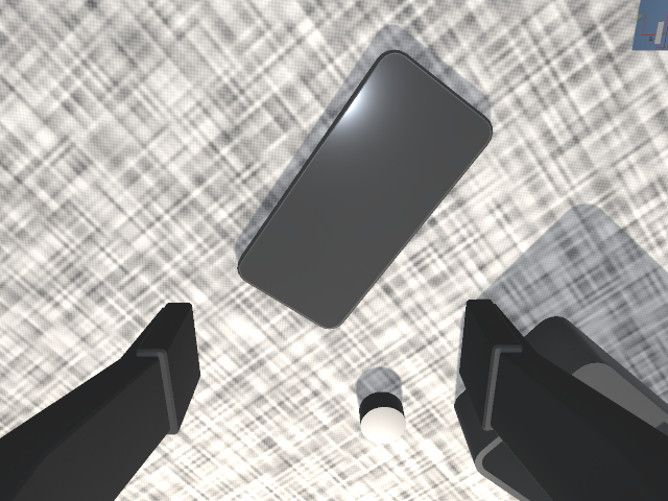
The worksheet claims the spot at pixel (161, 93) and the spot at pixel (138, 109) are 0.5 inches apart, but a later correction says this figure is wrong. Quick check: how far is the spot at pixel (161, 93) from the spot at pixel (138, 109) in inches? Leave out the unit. 0.6
